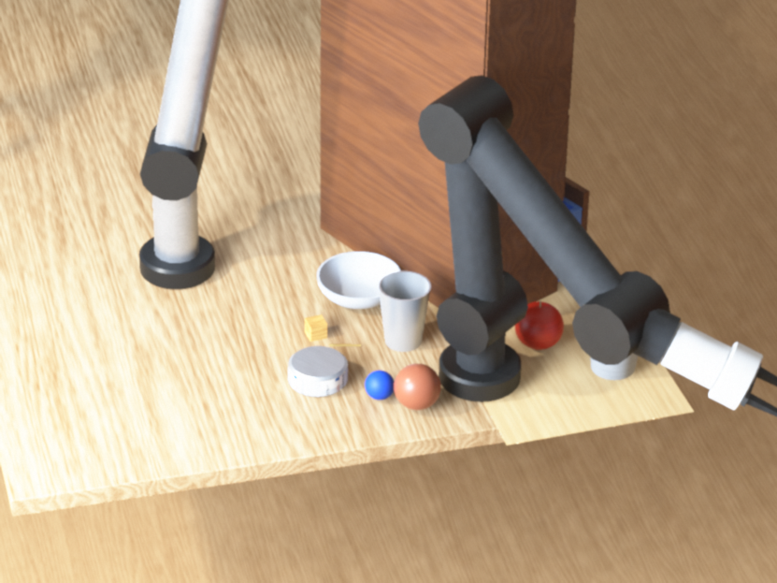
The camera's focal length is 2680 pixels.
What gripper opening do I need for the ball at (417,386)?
0.07 m.
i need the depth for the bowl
4.08 m.
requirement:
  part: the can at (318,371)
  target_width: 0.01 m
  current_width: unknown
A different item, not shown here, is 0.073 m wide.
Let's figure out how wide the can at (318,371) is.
0.08 m.
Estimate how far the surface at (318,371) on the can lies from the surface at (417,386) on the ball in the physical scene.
0.15 m.
